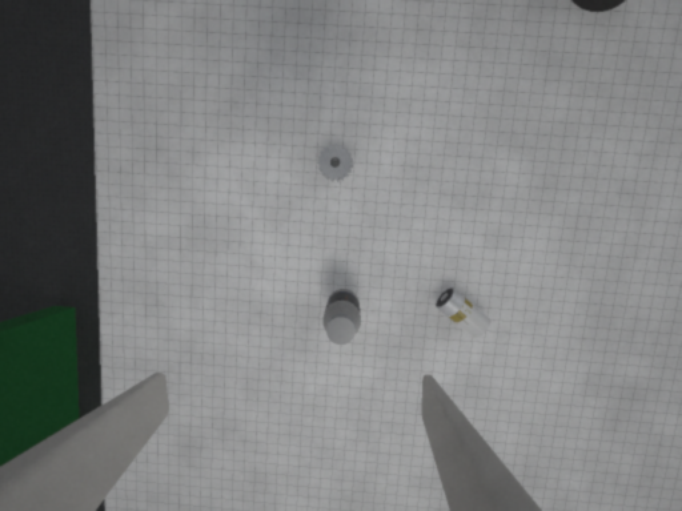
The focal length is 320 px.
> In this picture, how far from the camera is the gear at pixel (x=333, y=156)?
0.385 m
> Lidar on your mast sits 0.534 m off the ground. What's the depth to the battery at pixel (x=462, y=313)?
0.391 m
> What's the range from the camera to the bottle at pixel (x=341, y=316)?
0.331 m
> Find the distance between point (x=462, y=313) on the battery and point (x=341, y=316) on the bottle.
0.16 m
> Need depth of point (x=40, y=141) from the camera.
1.296 m
